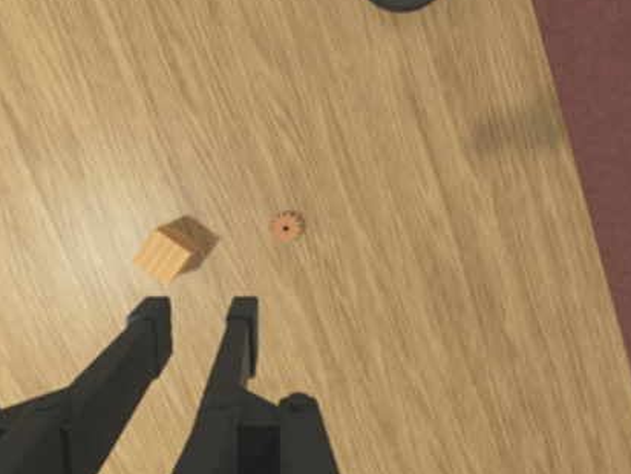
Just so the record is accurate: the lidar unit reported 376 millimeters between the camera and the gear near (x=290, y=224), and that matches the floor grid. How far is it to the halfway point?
188 millimeters
